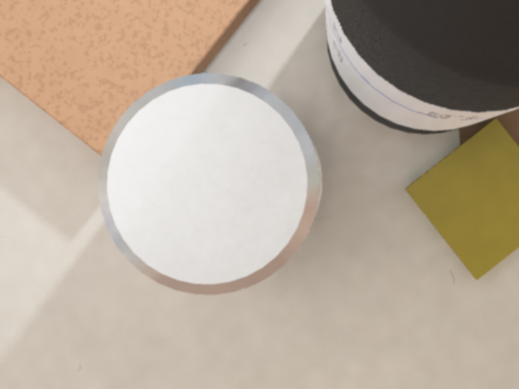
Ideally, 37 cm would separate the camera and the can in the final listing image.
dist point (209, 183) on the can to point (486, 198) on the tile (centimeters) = 15
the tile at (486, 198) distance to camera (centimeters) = 42
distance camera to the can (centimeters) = 32
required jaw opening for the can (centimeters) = 7
